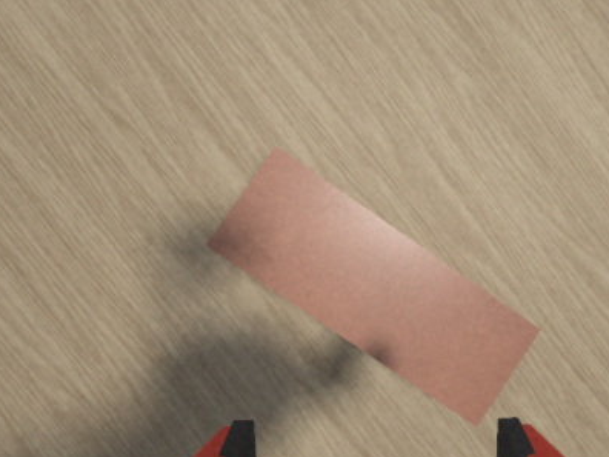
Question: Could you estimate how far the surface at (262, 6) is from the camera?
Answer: approximately 27.6 cm

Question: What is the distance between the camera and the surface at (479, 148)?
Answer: approximately 27.4 cm

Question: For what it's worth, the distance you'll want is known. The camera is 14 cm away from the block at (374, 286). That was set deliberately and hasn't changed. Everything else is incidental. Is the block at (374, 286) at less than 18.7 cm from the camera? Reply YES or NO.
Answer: YES

